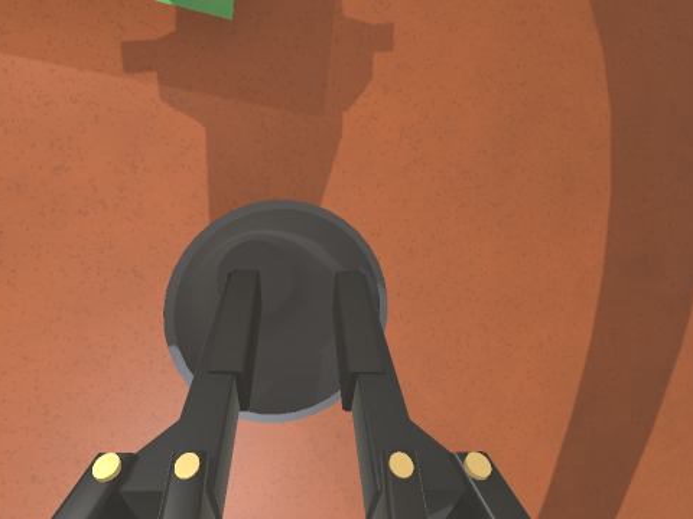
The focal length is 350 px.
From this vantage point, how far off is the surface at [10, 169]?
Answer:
approximately 15.9 cm
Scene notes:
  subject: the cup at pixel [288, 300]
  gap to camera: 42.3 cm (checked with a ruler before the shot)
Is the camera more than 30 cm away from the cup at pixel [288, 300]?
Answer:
yes
